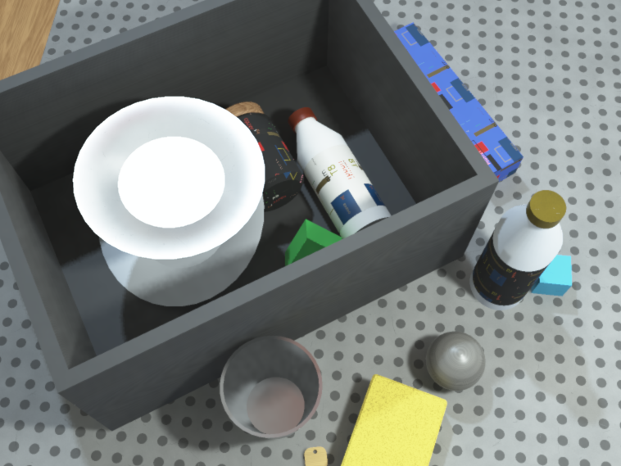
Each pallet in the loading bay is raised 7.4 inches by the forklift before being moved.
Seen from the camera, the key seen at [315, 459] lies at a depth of 27.8 inches.
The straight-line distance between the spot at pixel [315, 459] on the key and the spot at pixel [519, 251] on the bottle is 10.7 inches.
